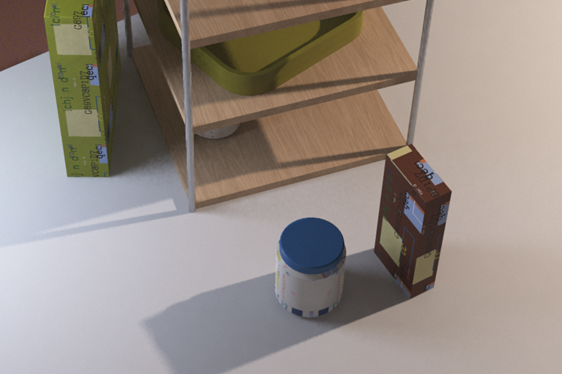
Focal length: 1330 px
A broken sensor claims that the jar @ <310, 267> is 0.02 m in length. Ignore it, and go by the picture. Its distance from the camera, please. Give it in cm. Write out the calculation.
Physical span ~ 12.7 cm
Edge pixels: (308, 316), (312, 217)
Span in pixels = sqrt((312 - 308)**2 + (316 - 217)**2) = 99 px
Depth = focal length * physical span / span in pixels = 1330 * 12.7 / 99 = 170.6 cm
